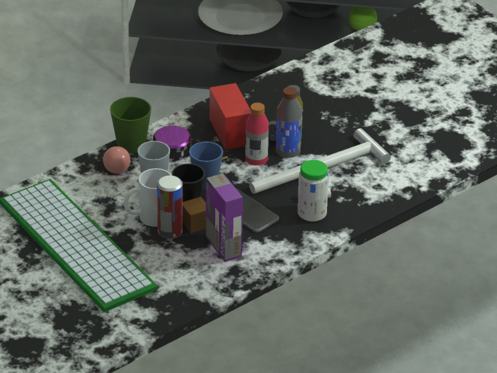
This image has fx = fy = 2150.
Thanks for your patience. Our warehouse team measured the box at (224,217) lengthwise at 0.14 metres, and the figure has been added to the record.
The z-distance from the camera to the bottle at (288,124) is 3.63 metres.
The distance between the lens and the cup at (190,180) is 3.56 metres.
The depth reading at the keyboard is 3.46 metres.
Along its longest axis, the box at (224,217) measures 0.14 metres.
